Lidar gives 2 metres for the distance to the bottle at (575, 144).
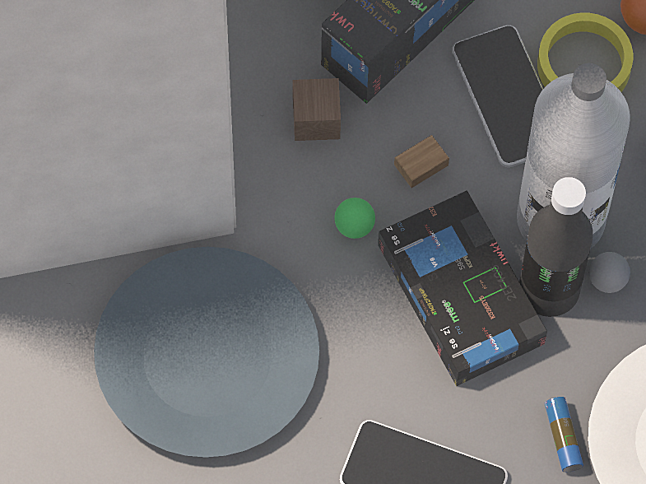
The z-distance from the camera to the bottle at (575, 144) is 2 metres.
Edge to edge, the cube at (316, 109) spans 0.03 metres.
